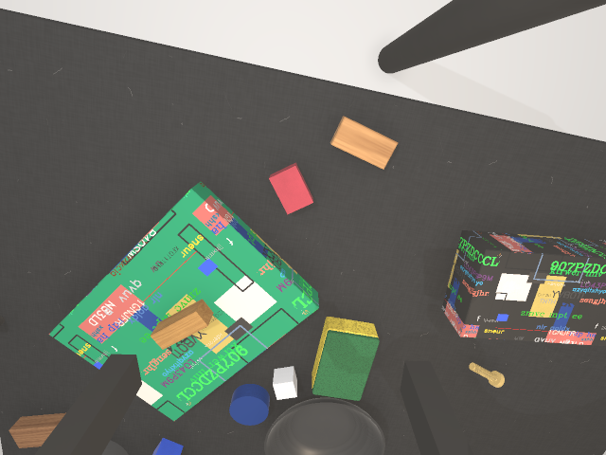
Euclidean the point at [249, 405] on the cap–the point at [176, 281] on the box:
202 millimeters.
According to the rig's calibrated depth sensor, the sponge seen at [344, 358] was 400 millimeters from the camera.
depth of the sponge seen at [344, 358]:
400 millimeters.
